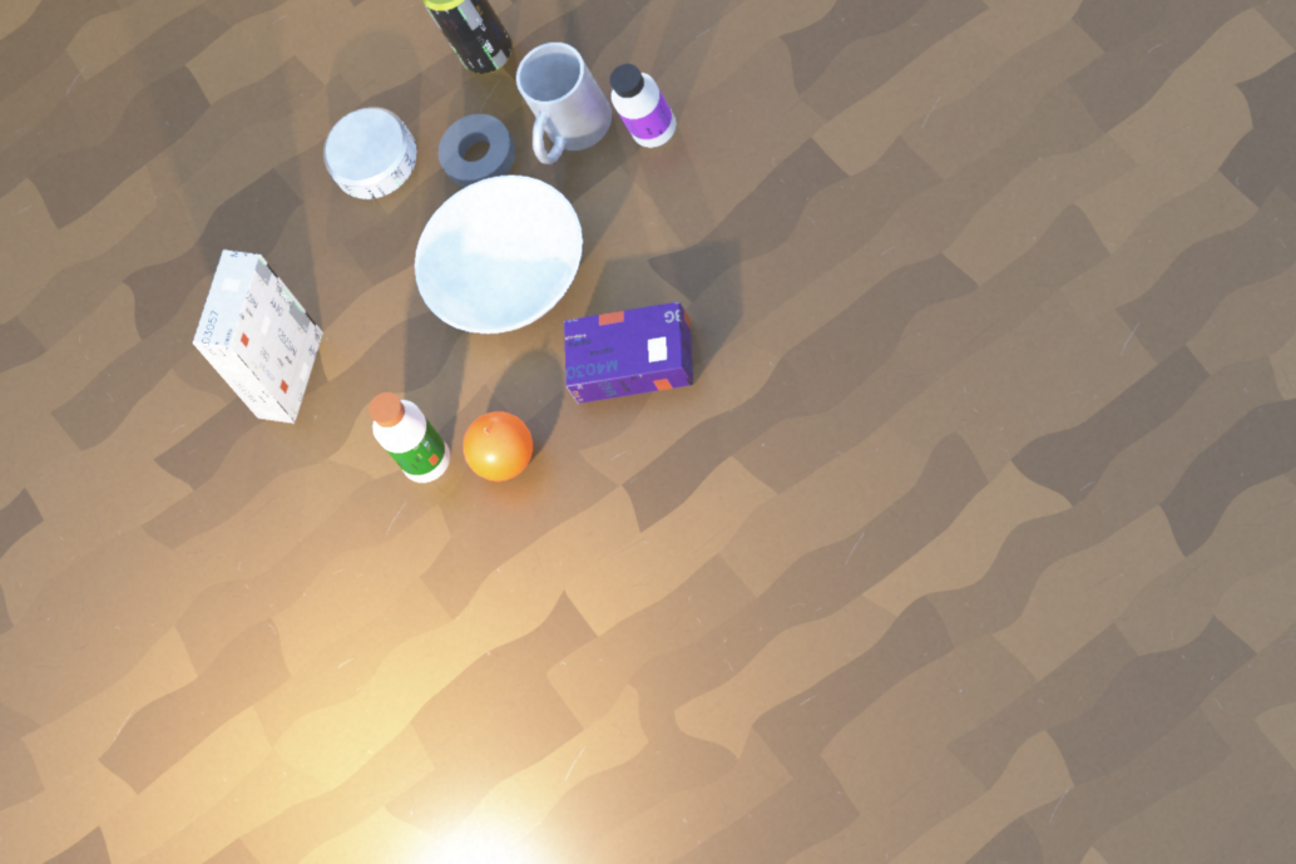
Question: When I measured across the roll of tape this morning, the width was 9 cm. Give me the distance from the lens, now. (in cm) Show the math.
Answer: Actual size = 9.0 cm (from the question)
Edge pixels: (439, 159), (512, 137)
Apparent size = √((512 − 439)² + (159 − 137)²) = 76 px
Focal length ≈ 4340 px
Distance = focal length × actual size / apparent size = 4340 × 9.0 / 76 = 513.9 cm
